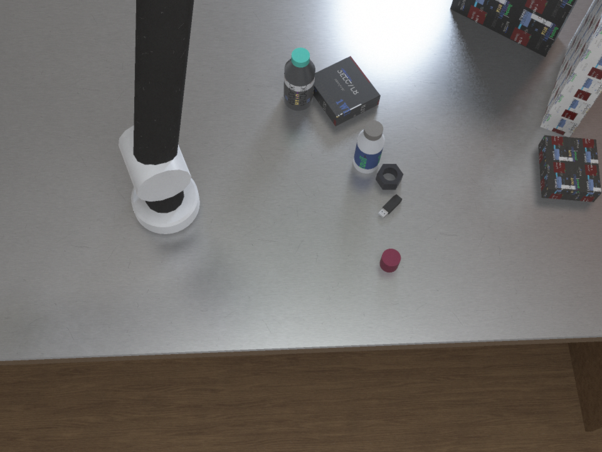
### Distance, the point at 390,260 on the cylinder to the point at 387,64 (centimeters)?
39.6 cm

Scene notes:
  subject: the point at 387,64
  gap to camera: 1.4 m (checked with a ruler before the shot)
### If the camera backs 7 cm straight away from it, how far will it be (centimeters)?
147 cm

